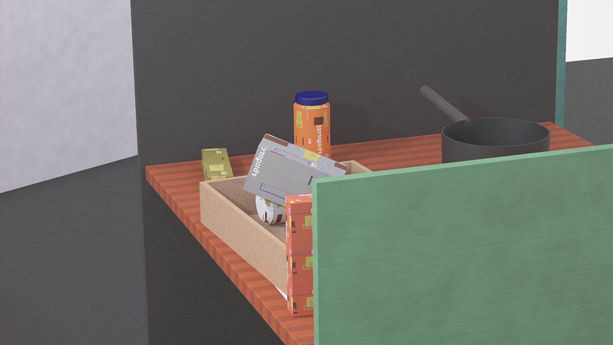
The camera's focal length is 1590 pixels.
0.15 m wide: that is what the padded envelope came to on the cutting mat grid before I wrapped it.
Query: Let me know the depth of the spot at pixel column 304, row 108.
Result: about 3.06 m
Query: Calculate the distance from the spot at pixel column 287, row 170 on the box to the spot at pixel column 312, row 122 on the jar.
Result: about 0.39 m
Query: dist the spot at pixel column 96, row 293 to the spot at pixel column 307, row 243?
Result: about 2.74 m
